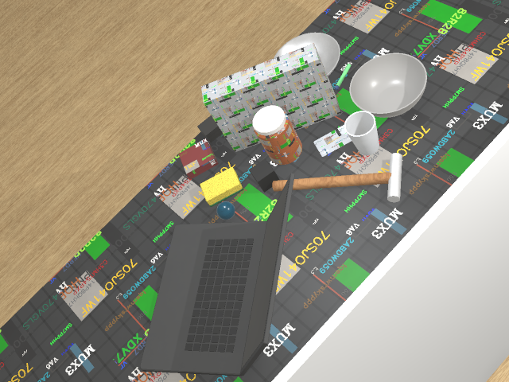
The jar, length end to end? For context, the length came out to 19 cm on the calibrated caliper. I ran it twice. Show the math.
True span ≈ 19.0 cm (your figure)
There's nothing to calculate: the length is 19.0 cm.
